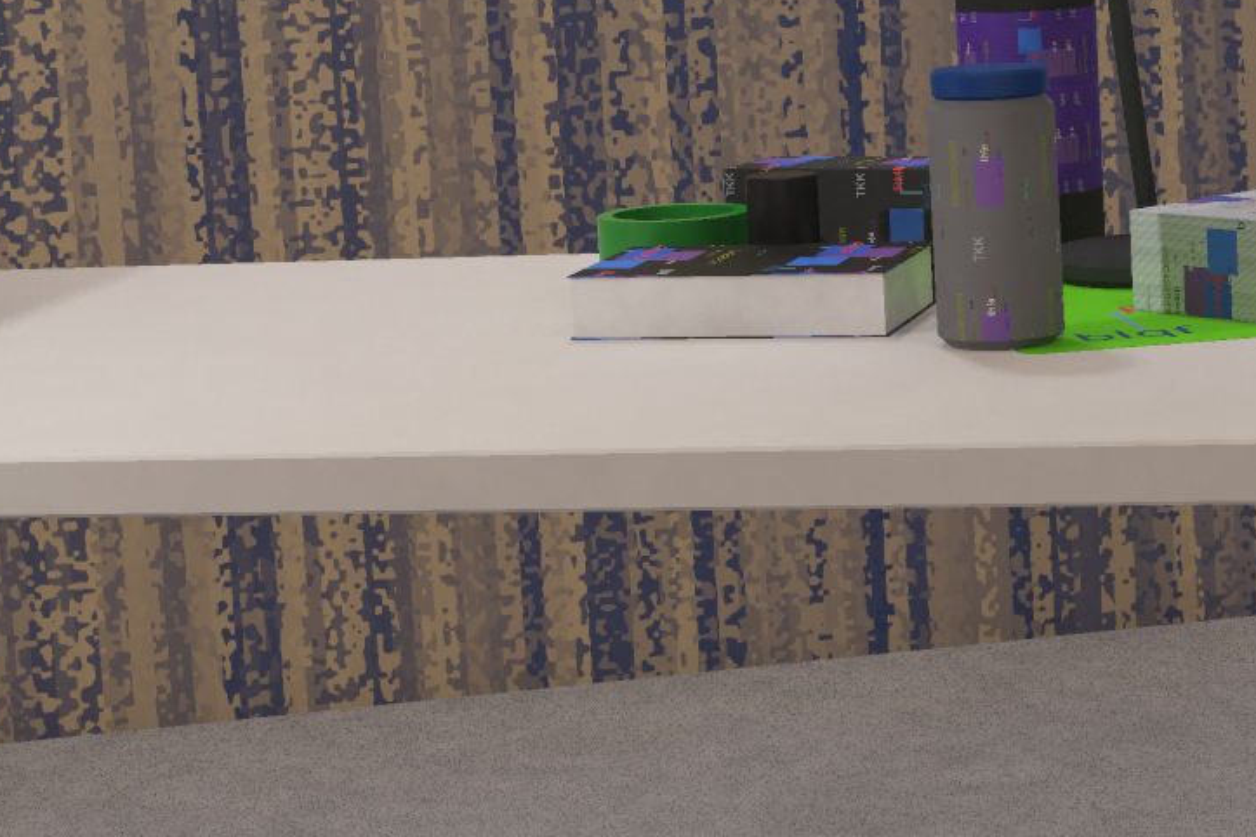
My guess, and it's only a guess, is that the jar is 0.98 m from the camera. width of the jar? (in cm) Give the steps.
Depth ≈ 184.3 cm
Edges: (931, 209), (1058, 203)
Apparent size = √((1058 − 931)² + (209 − 203)²) = 127 px
Focal length ≈ 3510 px
Actual size = depth × apparent size ÷ focal length = 184.3 × 127 ÷ 3510 = 6.7 cm
